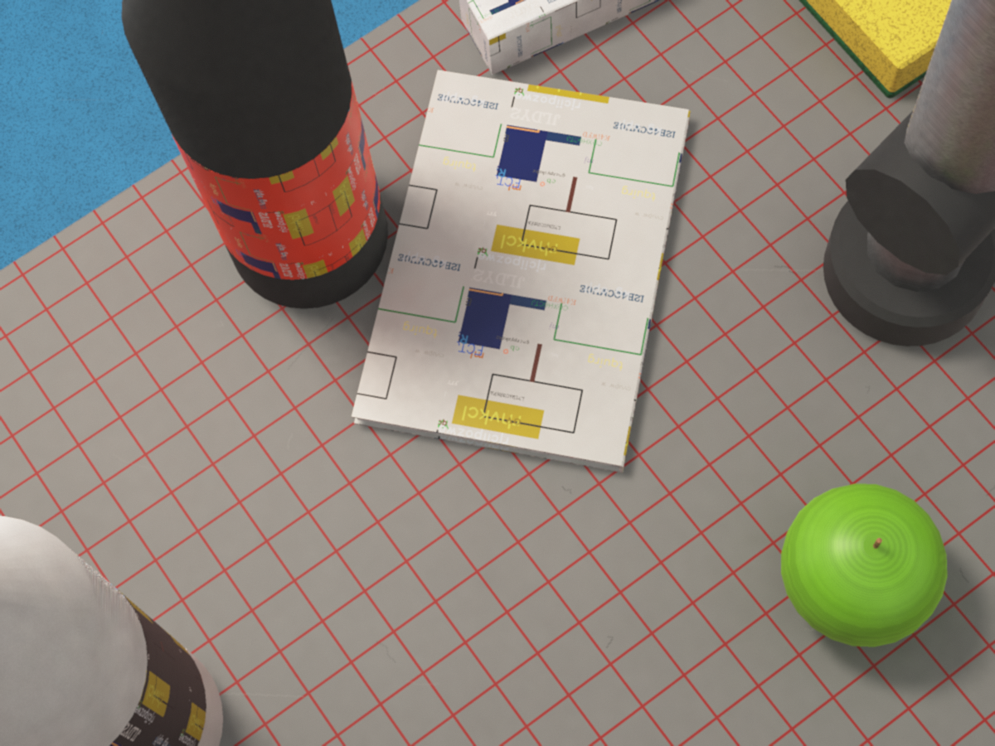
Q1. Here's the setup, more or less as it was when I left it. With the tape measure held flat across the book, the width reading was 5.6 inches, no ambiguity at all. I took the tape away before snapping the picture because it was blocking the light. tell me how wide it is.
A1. 5.6 inches.

